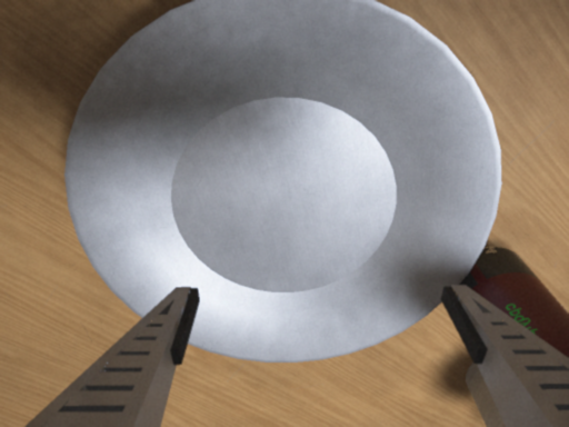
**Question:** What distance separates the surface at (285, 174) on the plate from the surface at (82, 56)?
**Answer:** It's about 4.7 inches.

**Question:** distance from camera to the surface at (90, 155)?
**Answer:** It's roughly 7.7 inches from the lens.

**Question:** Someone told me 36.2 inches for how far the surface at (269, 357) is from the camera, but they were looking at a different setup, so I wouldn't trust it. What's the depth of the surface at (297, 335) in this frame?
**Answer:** It's about 10.8 inches away.

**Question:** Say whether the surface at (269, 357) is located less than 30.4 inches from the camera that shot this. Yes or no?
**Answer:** Yes.

